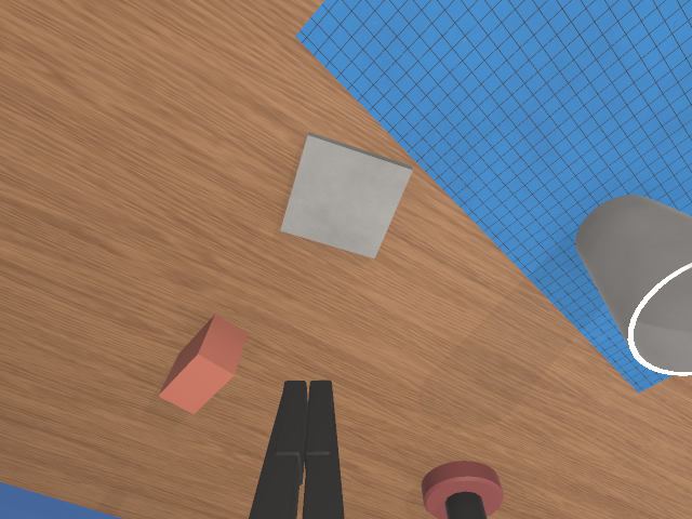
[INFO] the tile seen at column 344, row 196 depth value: 0.317 meters
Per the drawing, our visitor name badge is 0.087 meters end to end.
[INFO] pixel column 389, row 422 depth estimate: 0.458 meters
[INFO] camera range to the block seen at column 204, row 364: 0.349 meters
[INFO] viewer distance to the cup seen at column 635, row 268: 0.259 meters
